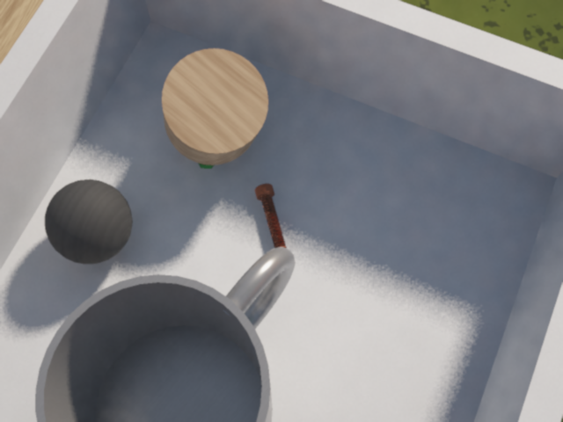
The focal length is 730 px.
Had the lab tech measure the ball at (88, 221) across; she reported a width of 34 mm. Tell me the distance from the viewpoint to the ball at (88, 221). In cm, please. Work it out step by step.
Physical span: about 3.4 cm (given)
Edges: (44, 221), (132, 221)
Apparent span = 132 - 44 = 88 px
Distance = focal length * physical span / apparent span = 730 * 3.4 / 88 = 28.2 cm
